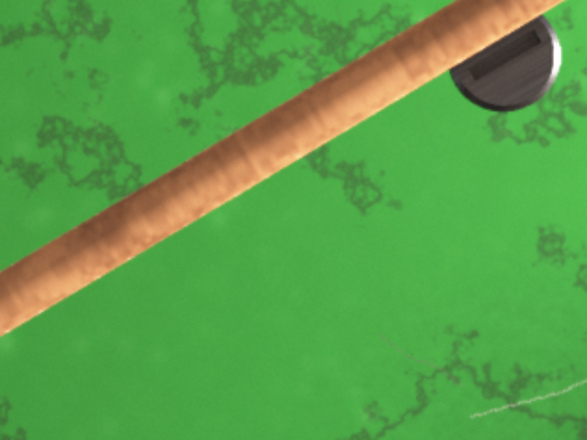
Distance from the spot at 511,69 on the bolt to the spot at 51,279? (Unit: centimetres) 14.1 cm or so.
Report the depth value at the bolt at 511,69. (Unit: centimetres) I'd estimate 122.1 cm.
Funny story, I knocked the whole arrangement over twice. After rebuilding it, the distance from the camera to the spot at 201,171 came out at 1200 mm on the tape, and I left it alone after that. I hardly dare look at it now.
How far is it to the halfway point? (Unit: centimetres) That would be 60 cm.
